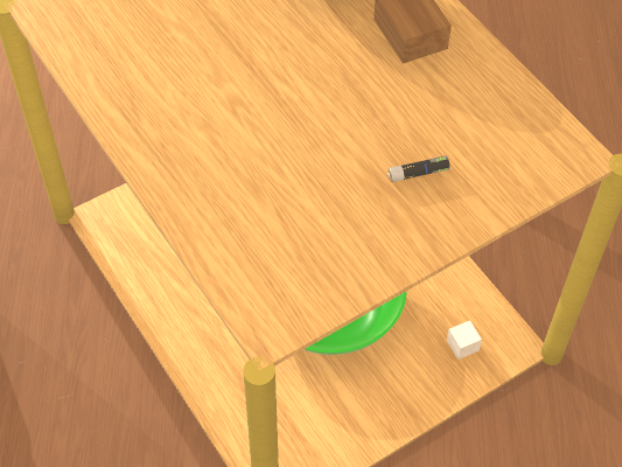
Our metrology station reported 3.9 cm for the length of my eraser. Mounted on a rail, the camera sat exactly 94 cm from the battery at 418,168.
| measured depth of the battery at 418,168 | 94 cm. |
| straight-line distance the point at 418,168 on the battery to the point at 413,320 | 34.2 cm. |
